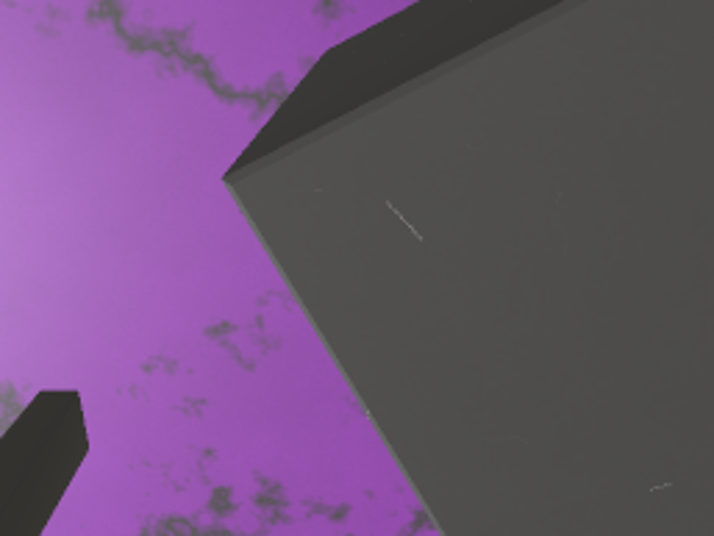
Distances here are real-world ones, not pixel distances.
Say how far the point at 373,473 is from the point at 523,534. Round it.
~4 inches.
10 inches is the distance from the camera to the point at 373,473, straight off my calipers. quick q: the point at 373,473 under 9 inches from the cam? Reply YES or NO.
NO.
